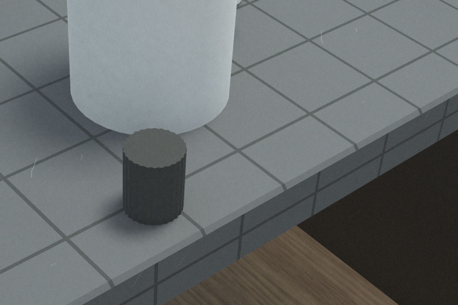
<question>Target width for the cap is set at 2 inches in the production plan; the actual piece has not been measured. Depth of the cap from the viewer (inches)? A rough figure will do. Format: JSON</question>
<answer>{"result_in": 15}</answer>
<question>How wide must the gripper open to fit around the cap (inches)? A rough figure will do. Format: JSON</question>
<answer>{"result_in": 1}</answer>
